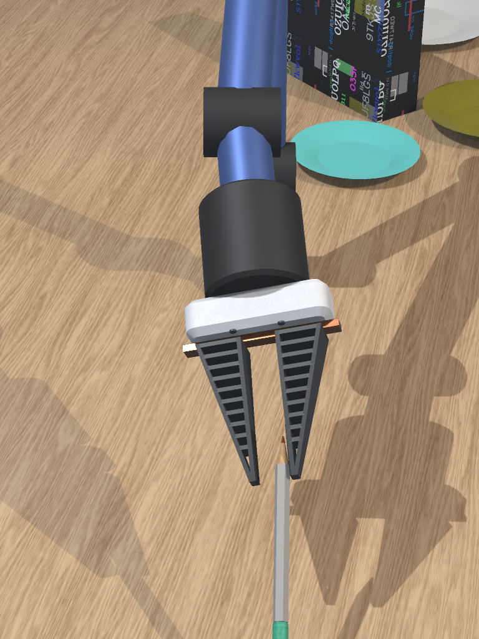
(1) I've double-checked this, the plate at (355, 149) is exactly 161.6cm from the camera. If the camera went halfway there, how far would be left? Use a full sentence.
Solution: Going by the figure you gave, it's 80.8cm.
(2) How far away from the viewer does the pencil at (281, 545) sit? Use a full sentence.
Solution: In camera coordinates, the pencil at (281, 545) has a depth of 95.8cm.
